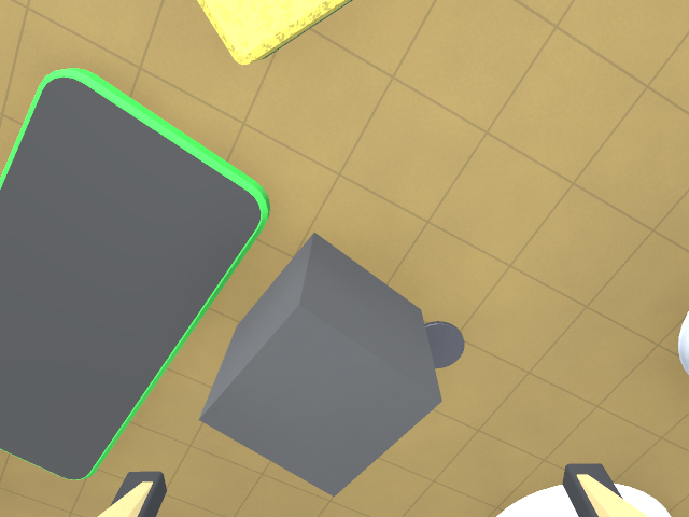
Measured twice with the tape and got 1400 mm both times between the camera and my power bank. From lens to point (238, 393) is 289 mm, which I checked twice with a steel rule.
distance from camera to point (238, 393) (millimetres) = 289
